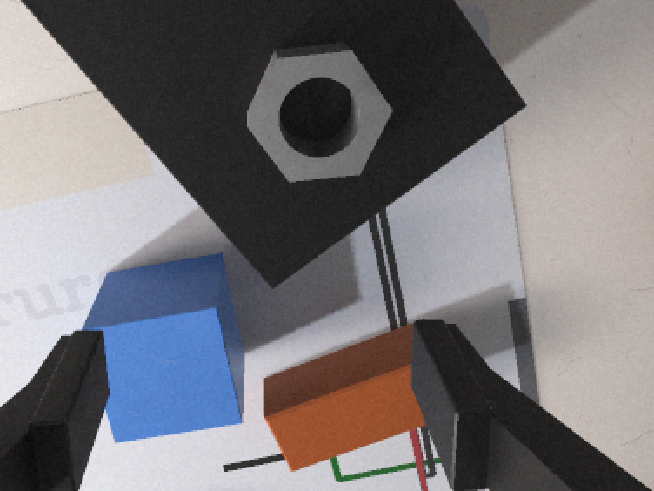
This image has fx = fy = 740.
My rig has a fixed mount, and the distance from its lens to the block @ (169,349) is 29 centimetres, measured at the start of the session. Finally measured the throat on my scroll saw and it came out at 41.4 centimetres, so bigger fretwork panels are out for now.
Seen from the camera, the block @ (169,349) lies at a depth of 29 centimetres.
